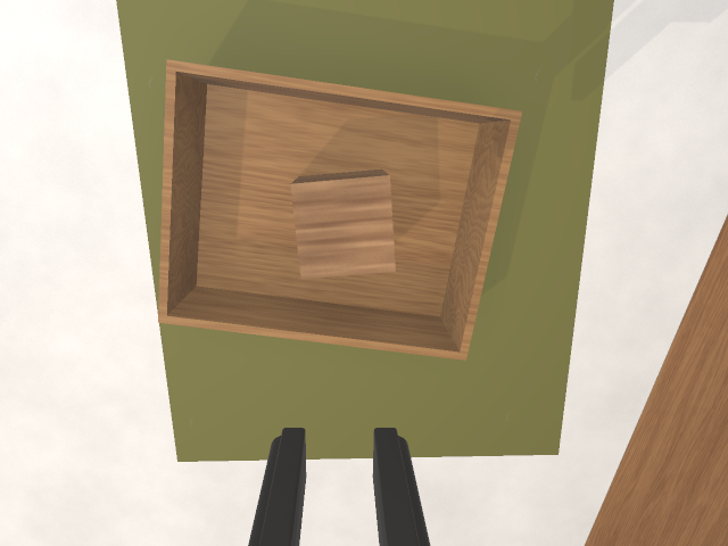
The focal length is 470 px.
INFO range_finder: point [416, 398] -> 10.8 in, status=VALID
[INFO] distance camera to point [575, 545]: 12.1 in
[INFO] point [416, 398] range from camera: 10.8 in
